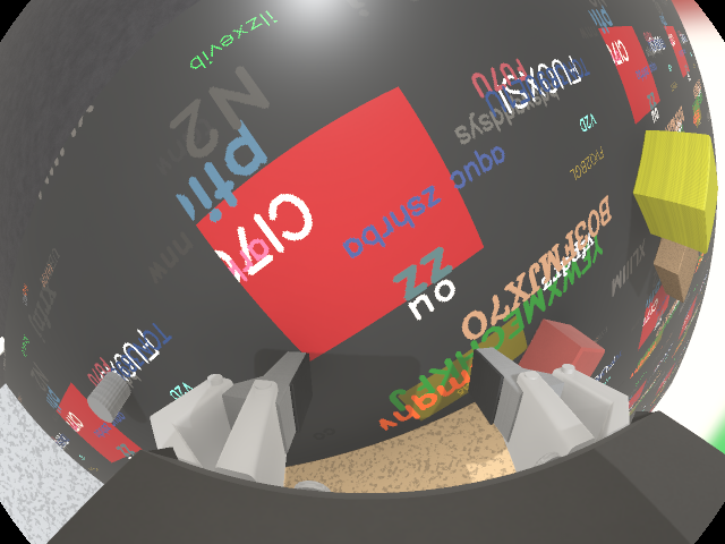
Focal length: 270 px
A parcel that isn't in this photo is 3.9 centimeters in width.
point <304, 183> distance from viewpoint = 7.8 centimeters
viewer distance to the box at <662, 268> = 11.9 centimeters
